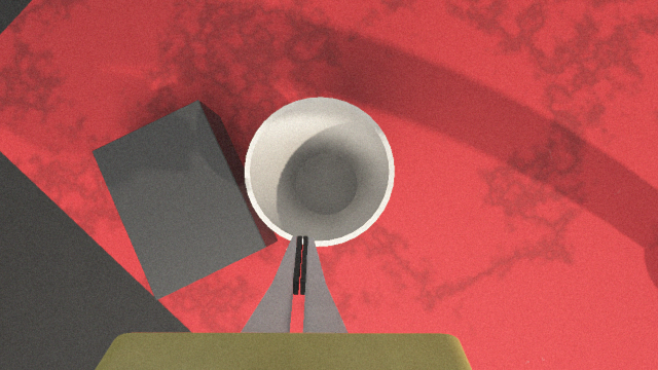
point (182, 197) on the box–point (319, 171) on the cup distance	11.2 centimeters
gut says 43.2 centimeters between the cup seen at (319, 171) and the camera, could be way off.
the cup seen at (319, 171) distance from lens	30 centimeters
